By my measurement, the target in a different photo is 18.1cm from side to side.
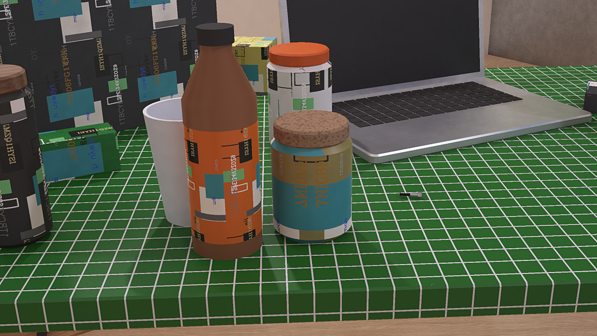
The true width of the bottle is 6.1cm.
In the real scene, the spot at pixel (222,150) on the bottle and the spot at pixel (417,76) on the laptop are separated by 56.5cm, point to point.
